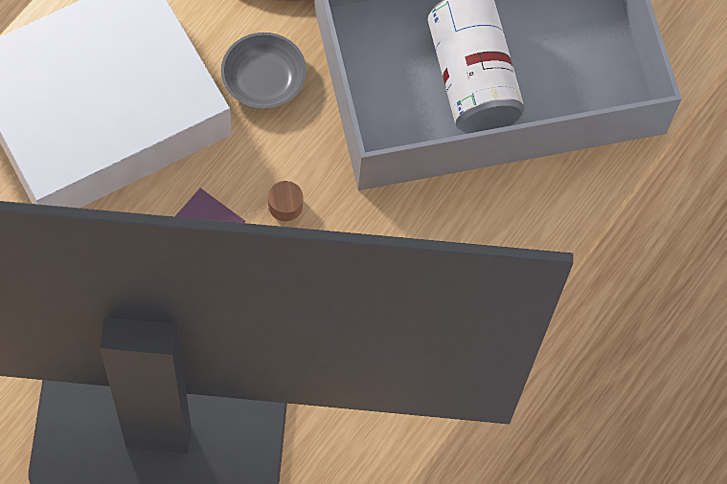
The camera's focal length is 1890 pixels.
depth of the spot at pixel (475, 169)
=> 5.9 ft
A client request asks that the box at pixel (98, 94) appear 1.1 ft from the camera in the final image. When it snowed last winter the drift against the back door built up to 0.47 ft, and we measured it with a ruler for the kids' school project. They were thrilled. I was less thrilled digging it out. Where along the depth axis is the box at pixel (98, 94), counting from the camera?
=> 5.7 ft
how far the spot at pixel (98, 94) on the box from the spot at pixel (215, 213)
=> 0.5 ft
